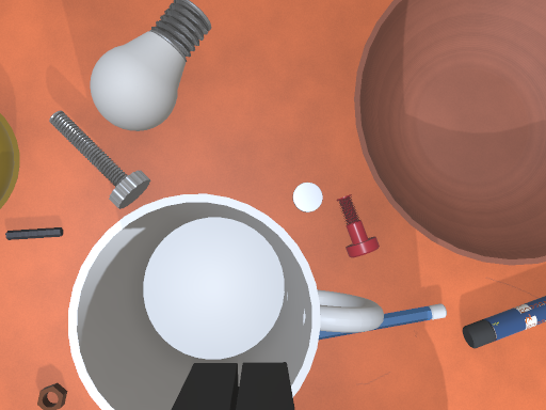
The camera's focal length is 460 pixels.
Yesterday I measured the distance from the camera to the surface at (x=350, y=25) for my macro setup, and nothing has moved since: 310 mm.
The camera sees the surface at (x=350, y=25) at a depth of 310 mm.
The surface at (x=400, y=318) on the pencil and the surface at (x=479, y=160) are 115 mm apart.
